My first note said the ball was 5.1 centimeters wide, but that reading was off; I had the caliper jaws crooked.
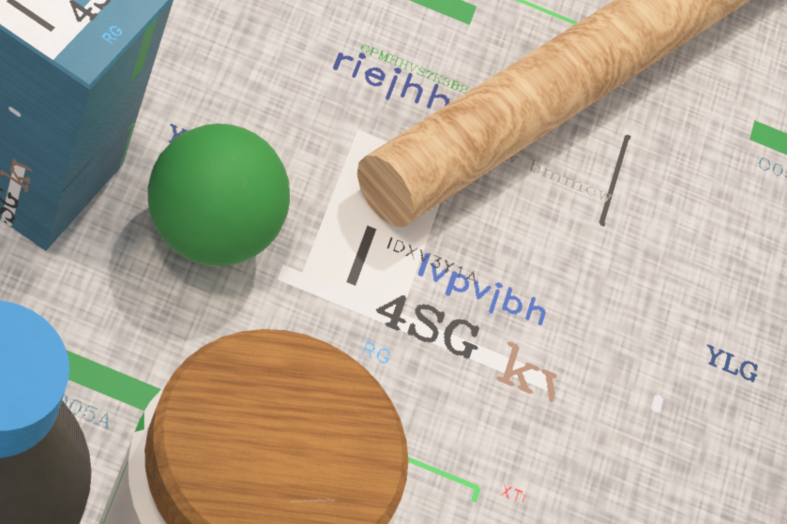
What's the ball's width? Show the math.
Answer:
Distance from the camera ≈ 64.7 cm
Edges: (148, 194), (289, 194)
Apparent size = 289 - 148 = 141 px
Focal length ≈ 2220 px
Actual size = distance from the camera · apparent size / focal length = 64.7 · 141 / 2220 = 4.1 cm
